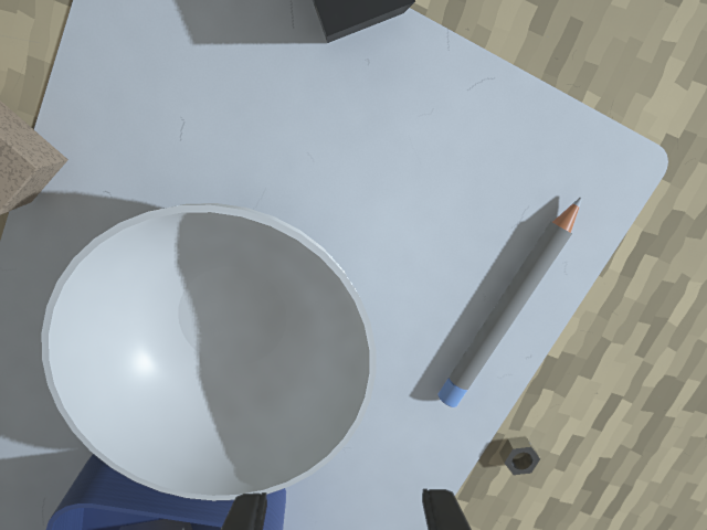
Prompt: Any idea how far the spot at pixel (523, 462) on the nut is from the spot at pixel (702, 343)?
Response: 12.6 centimeters

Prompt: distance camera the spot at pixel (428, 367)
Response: 31.4 centimeters

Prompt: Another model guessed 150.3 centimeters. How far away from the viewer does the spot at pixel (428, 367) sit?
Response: 31.4 centimeters

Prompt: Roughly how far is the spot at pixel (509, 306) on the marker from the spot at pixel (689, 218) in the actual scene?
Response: 10.9 centimeters

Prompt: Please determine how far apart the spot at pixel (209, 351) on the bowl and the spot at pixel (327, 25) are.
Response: 18 centimeters

